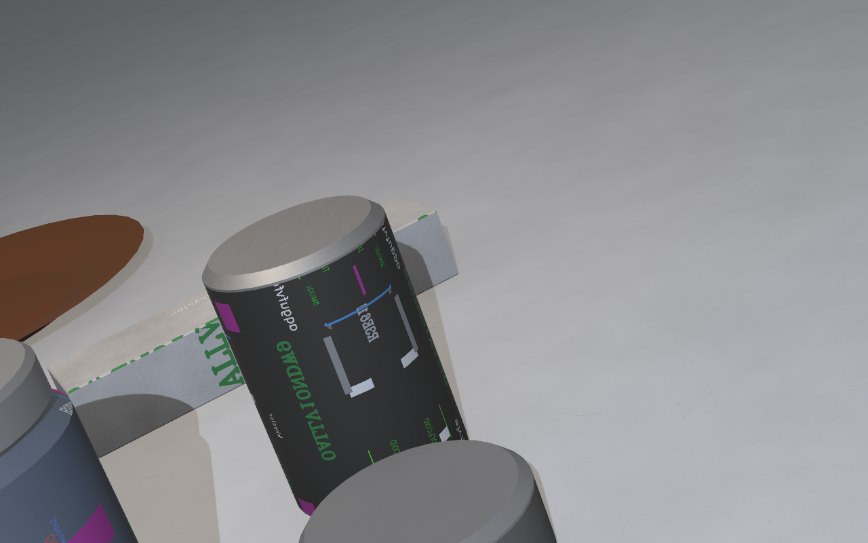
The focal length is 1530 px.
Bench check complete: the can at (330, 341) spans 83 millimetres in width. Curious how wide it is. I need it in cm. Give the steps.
Actual size = 8.3 cm (your figure)
So the width is 8.3 cm.
